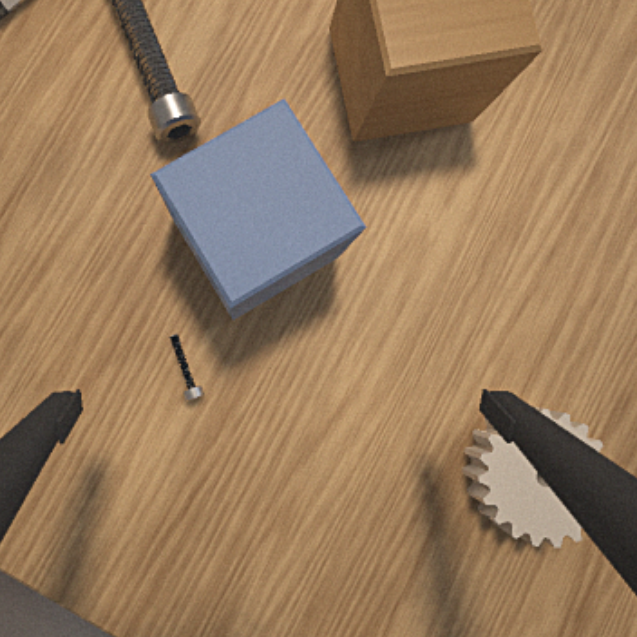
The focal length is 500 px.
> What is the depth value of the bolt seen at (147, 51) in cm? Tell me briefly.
18.1 centimetres or so.
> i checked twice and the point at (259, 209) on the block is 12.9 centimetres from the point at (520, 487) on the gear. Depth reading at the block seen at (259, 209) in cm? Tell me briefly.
14.3 centimetres from the camera.
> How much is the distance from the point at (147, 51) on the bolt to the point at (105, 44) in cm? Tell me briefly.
Straight line: 2.7 centimetres.
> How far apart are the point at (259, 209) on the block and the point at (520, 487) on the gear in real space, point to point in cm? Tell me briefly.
12.9 centimetres
